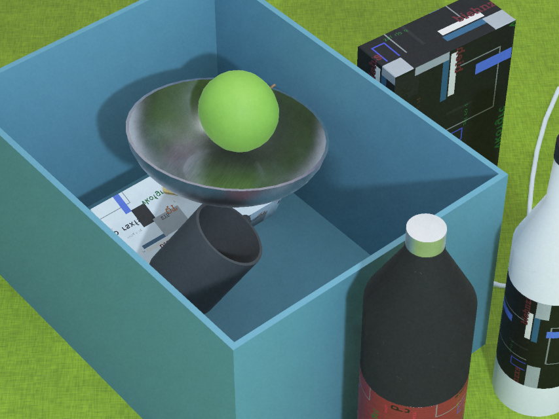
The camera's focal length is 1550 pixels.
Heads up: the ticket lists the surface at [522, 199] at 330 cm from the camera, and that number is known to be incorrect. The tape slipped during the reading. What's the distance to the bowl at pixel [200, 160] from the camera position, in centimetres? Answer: 146
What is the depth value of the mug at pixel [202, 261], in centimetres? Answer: 138
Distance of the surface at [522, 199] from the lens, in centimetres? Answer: 161
